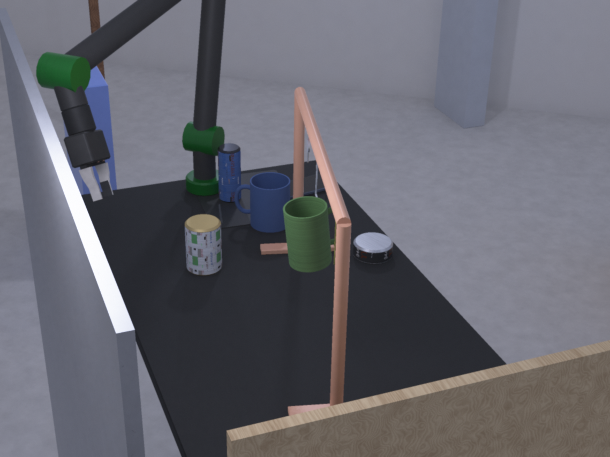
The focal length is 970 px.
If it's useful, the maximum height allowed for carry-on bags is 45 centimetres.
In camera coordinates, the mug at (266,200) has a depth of 213 centimetres.
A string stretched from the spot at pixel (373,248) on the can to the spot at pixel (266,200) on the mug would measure 26 centimetres.
